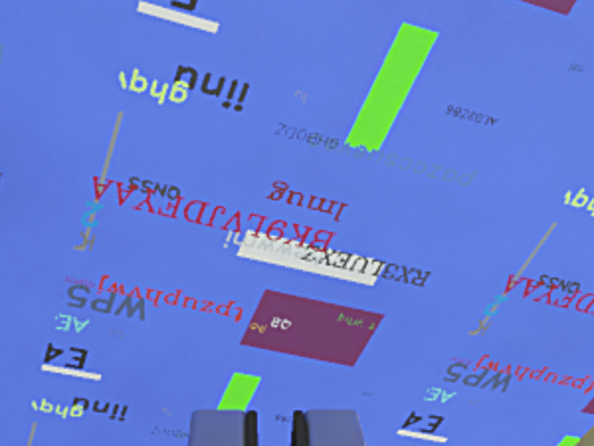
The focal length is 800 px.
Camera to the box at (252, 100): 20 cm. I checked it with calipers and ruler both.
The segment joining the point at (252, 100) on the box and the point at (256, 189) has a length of 3 cm.
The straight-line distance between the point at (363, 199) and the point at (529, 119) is 5 cm.
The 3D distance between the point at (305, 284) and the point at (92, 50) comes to 10 cm.
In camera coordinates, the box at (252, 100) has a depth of 20 cm.
